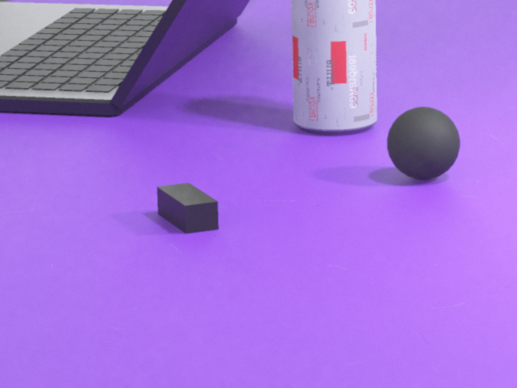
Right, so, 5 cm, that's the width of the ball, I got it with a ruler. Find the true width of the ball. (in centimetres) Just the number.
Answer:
5
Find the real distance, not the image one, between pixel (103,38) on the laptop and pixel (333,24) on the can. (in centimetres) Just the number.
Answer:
37
